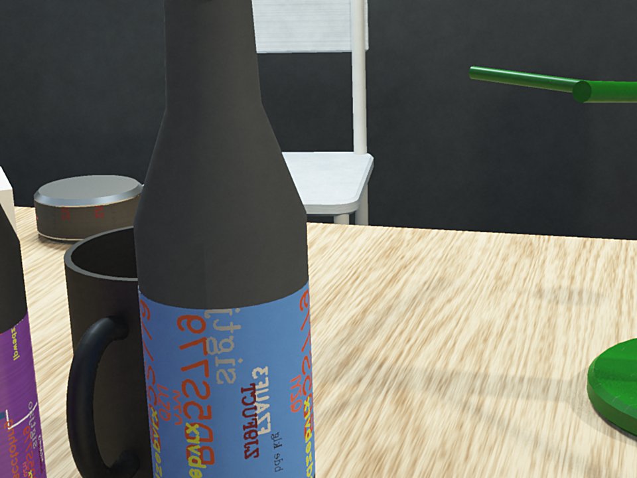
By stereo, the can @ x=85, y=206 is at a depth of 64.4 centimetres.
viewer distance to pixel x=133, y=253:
39.1 centimetres
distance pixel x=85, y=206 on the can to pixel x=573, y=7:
183 centimetres
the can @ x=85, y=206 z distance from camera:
64.4 centimetres
